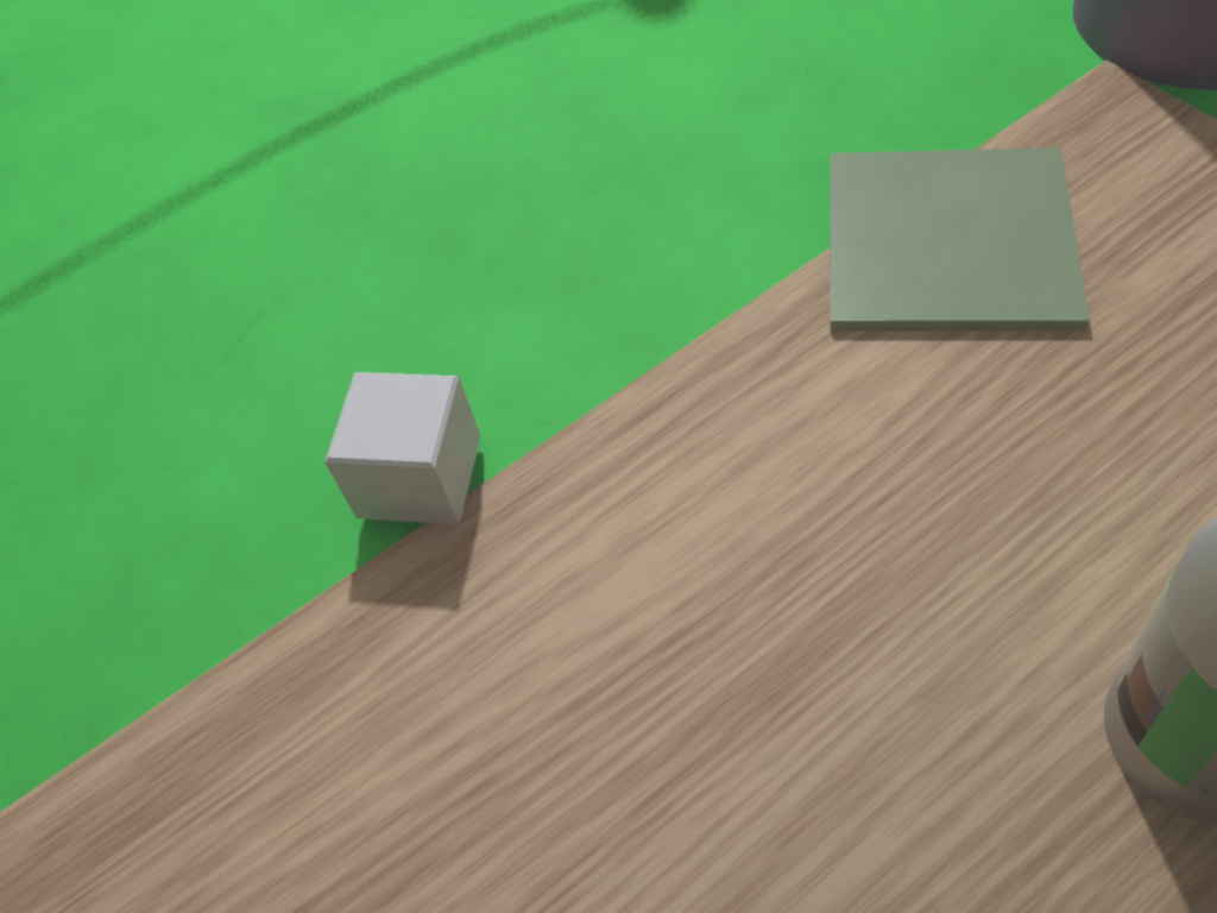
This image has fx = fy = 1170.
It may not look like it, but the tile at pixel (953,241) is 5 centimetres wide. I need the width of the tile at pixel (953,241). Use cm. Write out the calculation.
Physical size = 5.0 cm, as given
There's nothing to calculate: the width is 5.0 cm.
